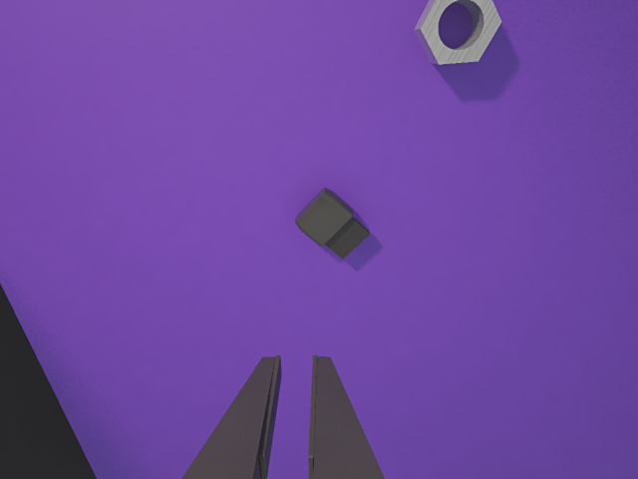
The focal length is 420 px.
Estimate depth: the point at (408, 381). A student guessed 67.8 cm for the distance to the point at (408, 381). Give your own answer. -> 30.7 cm.
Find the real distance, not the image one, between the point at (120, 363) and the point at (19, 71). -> 20.1 cm.
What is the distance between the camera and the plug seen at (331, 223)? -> 24 cm.
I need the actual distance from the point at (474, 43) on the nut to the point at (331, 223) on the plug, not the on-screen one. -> 11.4 cm.
